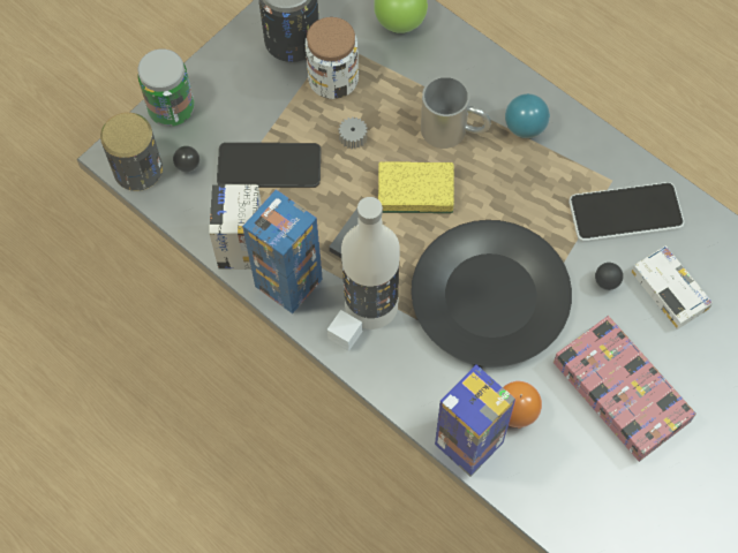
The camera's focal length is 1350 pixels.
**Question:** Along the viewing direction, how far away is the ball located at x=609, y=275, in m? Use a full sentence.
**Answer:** The z-distance from the camera to the ball located at x=609, y=275 is 1.9 meters.

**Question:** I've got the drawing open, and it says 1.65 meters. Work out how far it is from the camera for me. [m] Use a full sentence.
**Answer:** The distance from the camera to the ball located at x=609, y=275 is 1.65 meters.

